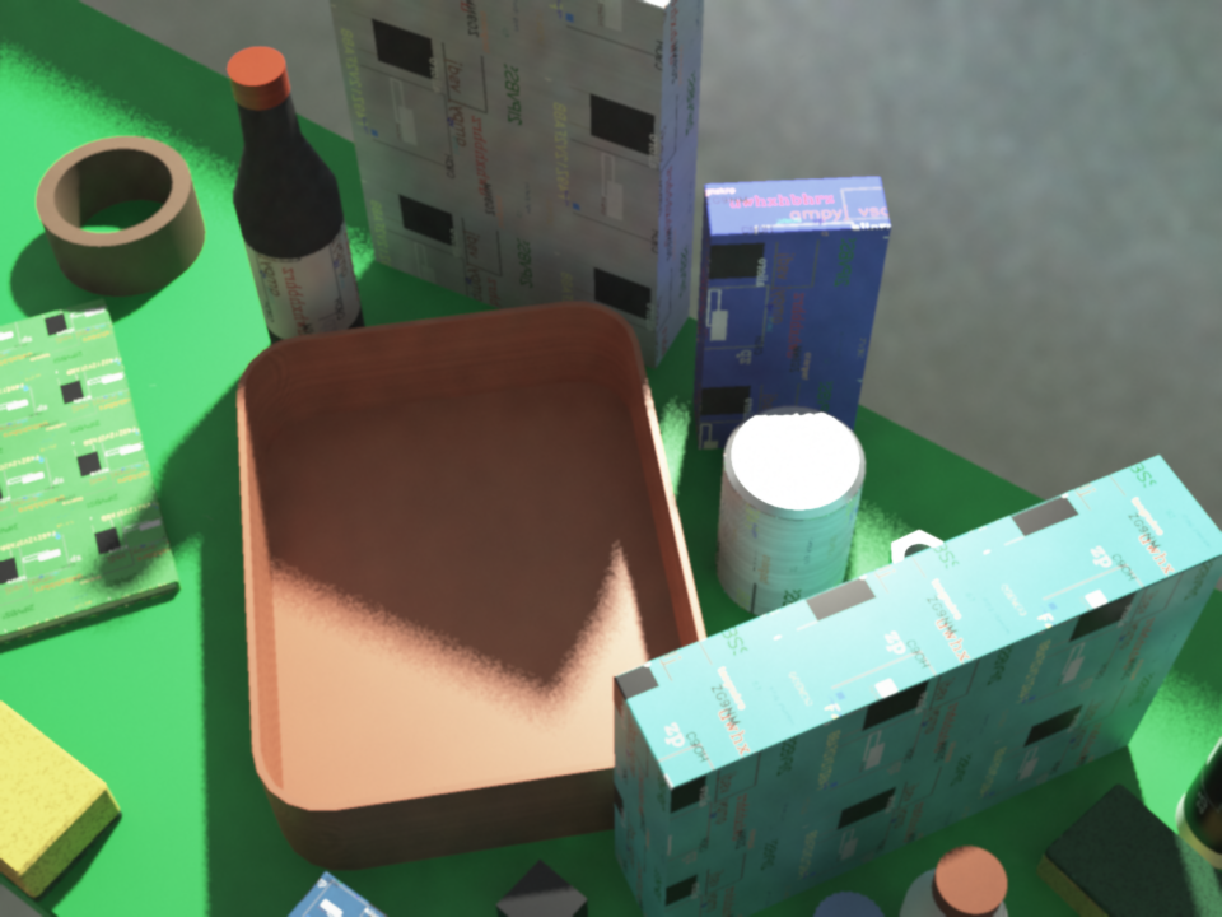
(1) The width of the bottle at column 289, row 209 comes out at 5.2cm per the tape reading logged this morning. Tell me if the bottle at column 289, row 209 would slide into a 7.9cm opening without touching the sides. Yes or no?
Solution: yes
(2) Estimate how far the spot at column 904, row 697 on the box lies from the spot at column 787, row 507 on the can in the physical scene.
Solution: I get 15.4cm.
